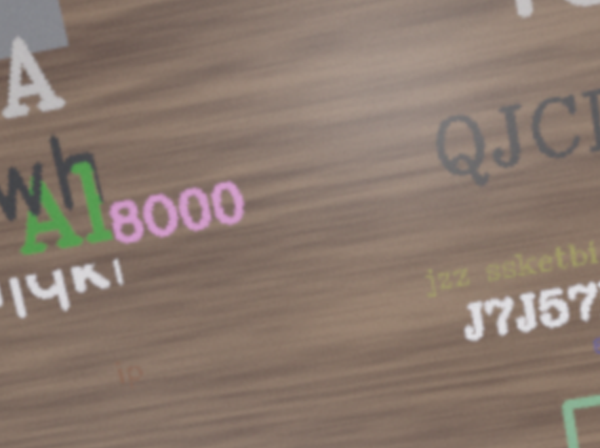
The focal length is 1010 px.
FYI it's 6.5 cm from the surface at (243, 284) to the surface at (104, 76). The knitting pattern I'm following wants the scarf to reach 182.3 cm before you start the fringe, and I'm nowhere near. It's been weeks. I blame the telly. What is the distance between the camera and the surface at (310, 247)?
27 cm.
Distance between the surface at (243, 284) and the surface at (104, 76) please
6.5 cm.
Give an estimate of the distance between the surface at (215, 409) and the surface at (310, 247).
5.2 cm.
